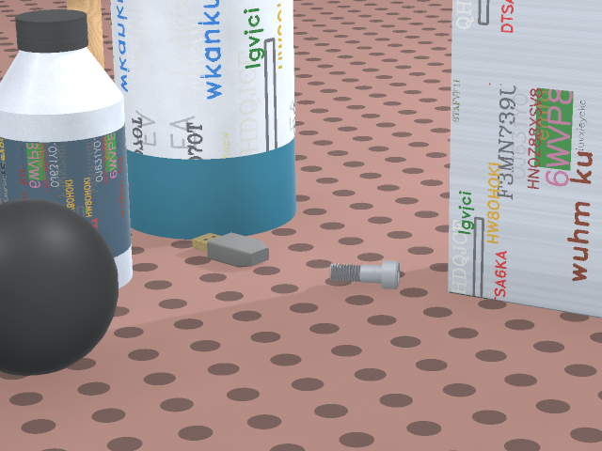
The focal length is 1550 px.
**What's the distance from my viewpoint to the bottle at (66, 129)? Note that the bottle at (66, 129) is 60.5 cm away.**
60.5 cm

